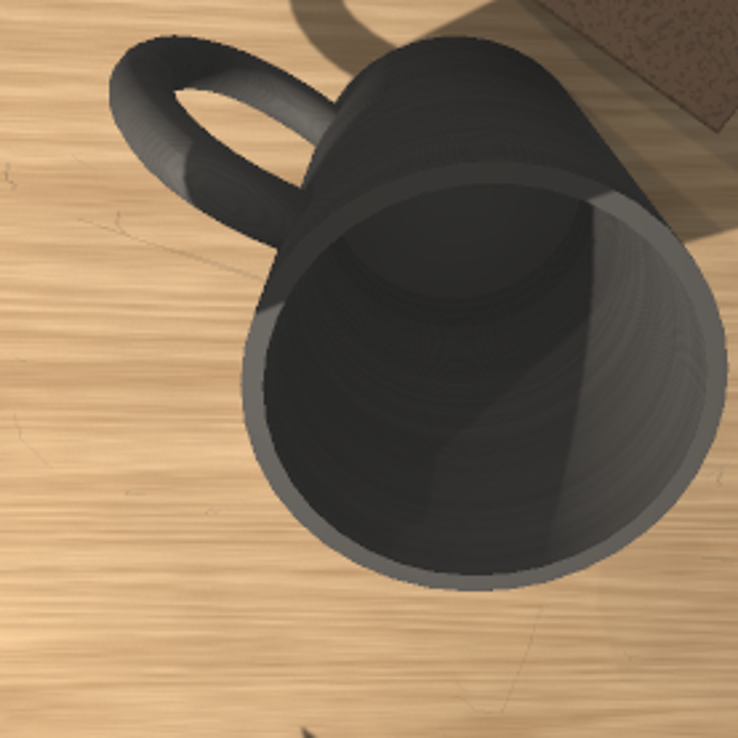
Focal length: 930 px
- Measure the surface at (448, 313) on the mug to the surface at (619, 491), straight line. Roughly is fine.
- 9 centimetres
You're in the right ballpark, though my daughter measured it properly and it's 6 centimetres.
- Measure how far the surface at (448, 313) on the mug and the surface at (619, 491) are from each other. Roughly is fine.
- 6 centimetres
